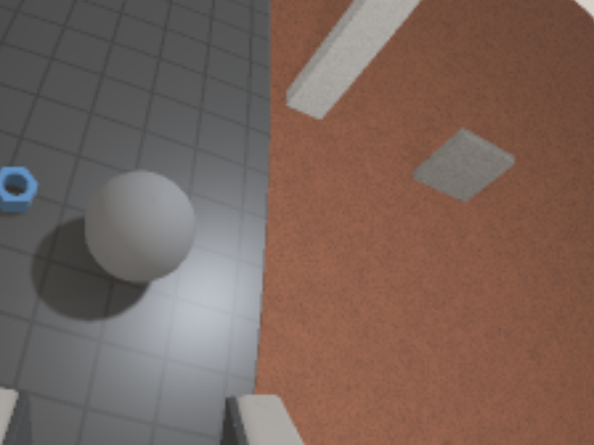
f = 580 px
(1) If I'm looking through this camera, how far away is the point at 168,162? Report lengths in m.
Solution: 0.41
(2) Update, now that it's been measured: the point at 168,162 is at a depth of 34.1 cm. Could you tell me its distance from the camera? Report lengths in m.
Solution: 0.341
